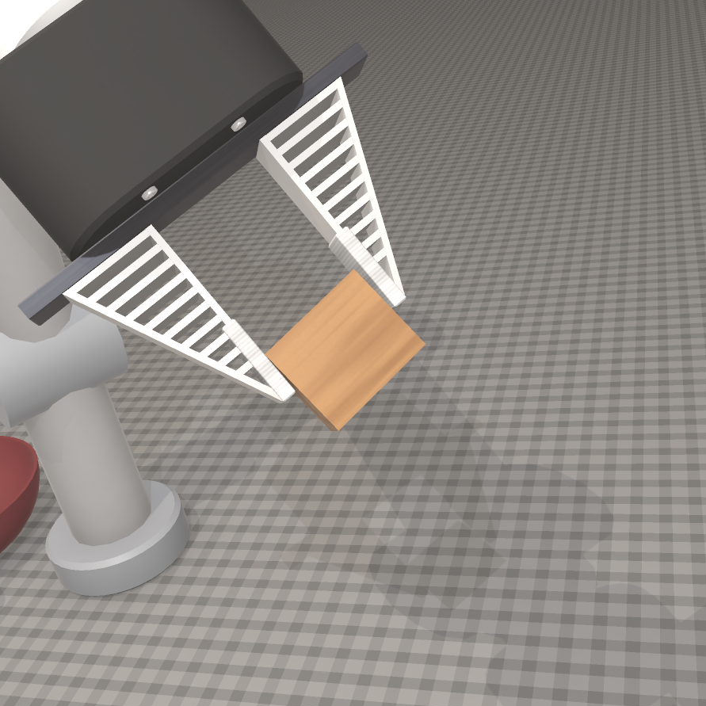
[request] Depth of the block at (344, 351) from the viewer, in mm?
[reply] 293 millimetres
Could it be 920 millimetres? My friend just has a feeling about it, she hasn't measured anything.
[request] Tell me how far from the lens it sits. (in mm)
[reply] 293 millimetres
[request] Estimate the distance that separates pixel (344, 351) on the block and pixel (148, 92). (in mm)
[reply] 96 millimetres
